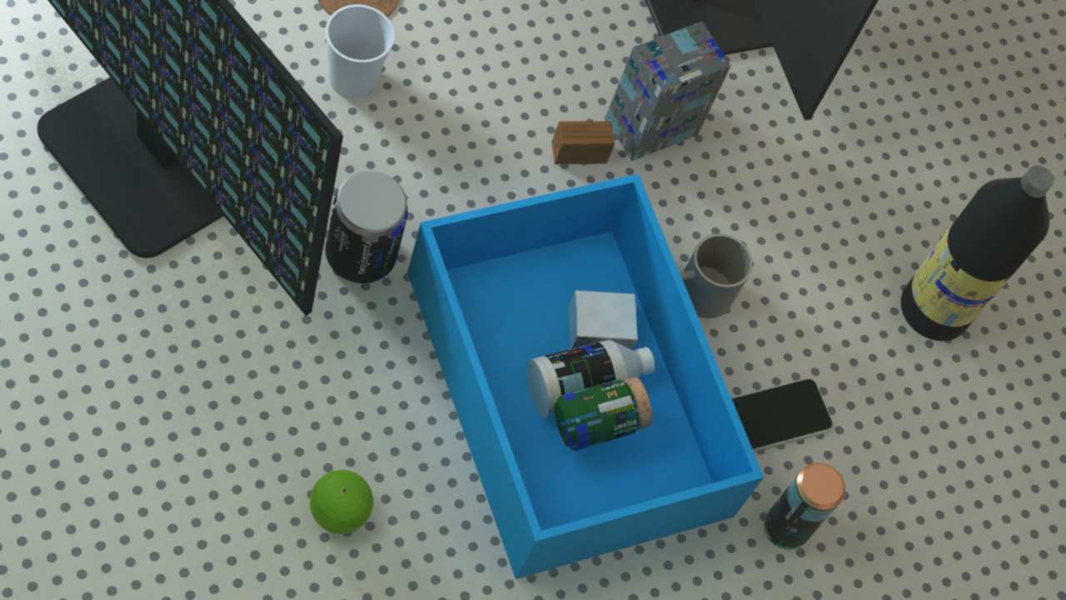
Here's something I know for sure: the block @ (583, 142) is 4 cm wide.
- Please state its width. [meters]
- 0.04 metres
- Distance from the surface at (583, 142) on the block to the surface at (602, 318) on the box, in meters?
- About 0.18 metres
